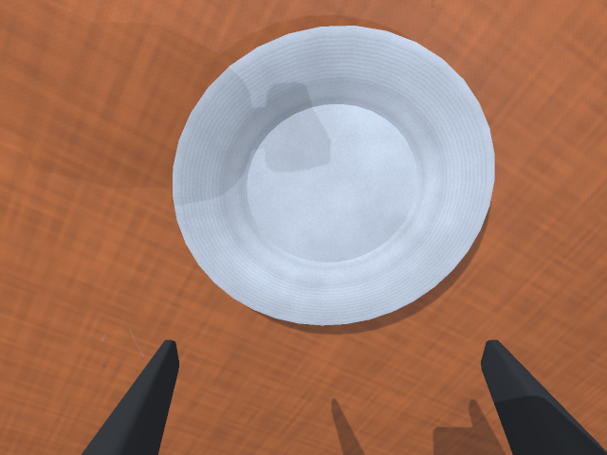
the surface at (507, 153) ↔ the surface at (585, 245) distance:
0.079 metres
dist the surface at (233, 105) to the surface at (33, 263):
0.14 metres
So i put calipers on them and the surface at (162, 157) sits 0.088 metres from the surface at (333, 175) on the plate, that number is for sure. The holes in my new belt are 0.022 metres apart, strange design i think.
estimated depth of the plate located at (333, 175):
0.233 metres
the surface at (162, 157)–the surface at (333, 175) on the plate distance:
0.088 metres
